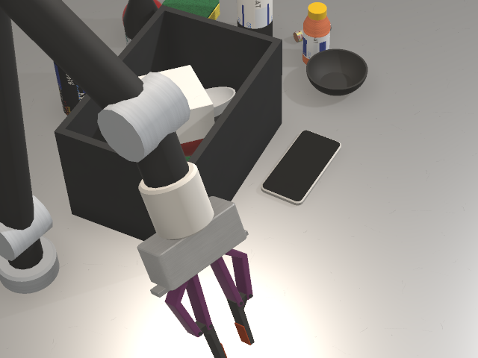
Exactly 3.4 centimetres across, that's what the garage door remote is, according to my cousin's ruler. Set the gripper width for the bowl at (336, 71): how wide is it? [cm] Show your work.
Distance ≈ 170.6 cm
Edges: (306, 72), (367, 72)
Span in the image = 367 − 306 = 61 px
Focal length ≈ 1060 px
True span = distance × span in the image ÷ focal length = 170.6 × 61 ÷ 1060 = 9.8 cm
